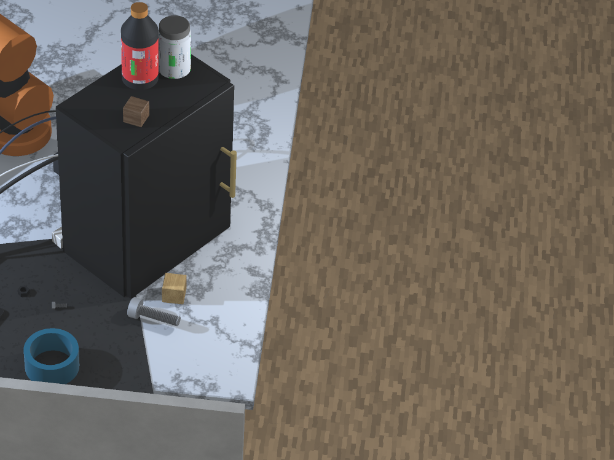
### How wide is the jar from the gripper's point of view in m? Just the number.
0.06

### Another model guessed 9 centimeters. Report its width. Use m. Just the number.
0.06

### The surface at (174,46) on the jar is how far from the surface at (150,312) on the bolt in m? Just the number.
0.5

